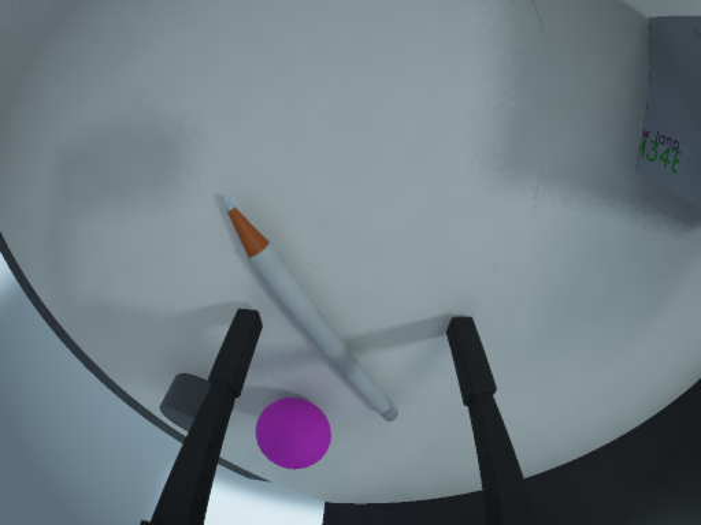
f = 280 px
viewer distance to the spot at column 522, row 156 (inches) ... 3
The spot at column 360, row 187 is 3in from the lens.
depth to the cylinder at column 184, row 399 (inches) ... 5
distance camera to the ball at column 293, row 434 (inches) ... 4
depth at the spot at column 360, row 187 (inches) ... 3
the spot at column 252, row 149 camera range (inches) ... 3
